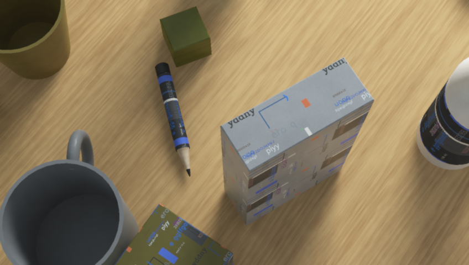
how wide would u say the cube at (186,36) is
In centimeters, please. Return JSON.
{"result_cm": 3.7}
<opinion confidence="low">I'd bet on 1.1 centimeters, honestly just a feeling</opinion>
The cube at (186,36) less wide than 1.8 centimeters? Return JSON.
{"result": false}
